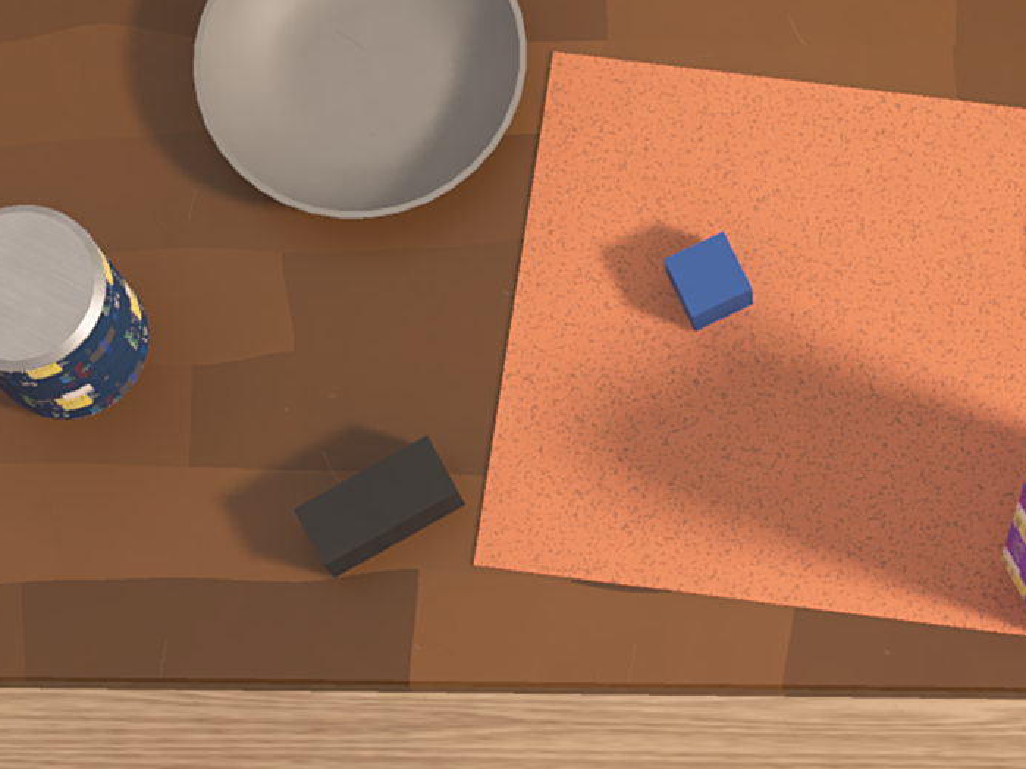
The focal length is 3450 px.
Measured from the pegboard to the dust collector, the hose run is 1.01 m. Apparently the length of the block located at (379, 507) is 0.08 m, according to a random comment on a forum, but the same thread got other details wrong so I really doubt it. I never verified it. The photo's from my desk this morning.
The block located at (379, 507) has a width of 0.04 m.
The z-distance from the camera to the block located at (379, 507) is 1.53 m.
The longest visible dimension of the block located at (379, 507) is 0.07 m.
